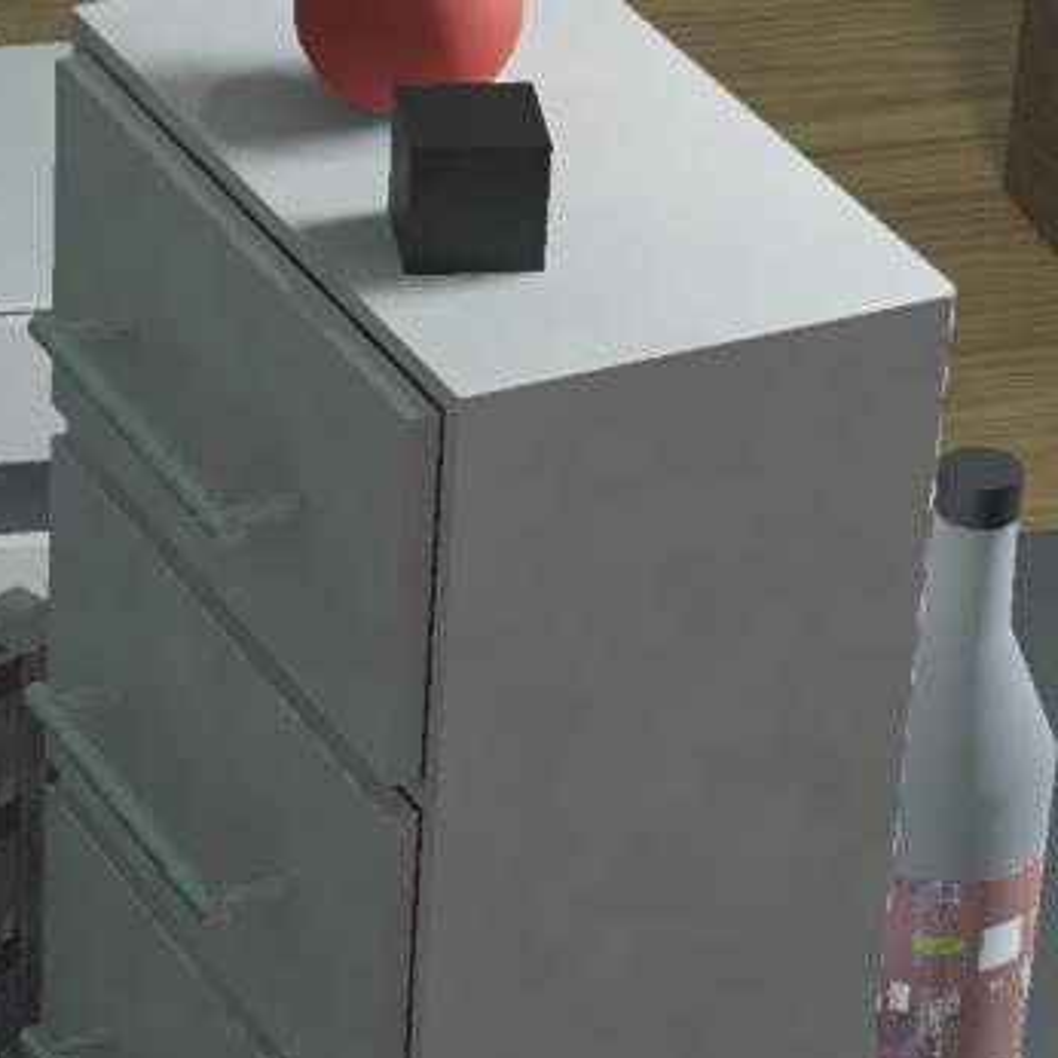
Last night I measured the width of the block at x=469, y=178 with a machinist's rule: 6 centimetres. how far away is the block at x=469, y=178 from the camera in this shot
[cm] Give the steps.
Real span ≈ 6.0 cm (your figure)
Endpoints: (389, 178), (548, 178)
Span in pixels = 548 − 389 = 159 px
Focal length ≈ 6000 px
Distance from the camera = focal length × real span ÷ span in pixels = 6000 × 6.0 ÷ 159 = 226.4 cm
